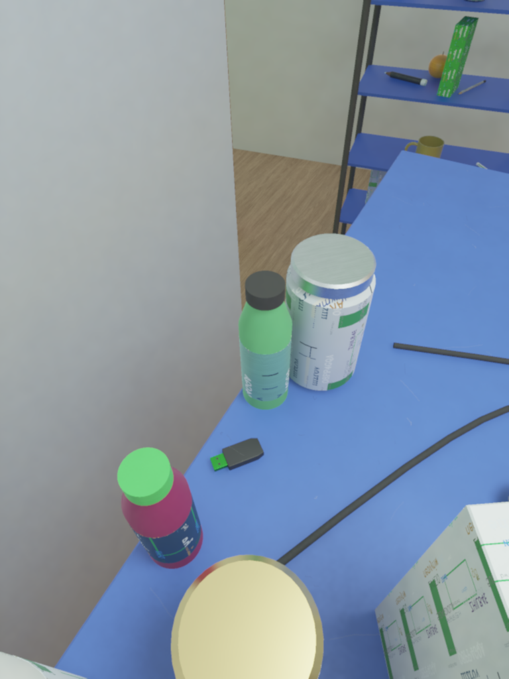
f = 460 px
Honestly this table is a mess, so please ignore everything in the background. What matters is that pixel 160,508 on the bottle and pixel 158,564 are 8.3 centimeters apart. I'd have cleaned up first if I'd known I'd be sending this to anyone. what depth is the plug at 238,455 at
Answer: 32.5 centimeters.
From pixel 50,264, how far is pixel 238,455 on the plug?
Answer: 32.3 centimeters.
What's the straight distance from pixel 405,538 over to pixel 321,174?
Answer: 191.8 centimeters.
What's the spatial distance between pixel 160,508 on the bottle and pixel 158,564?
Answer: 8.3 centimeters.
